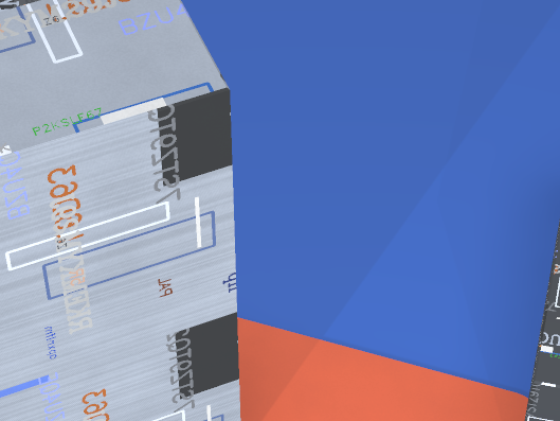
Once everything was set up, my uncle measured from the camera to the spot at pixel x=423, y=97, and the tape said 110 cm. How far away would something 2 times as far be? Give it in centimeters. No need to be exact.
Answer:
220 cm
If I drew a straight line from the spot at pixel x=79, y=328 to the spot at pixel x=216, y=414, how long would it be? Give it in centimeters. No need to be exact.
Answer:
12 cm
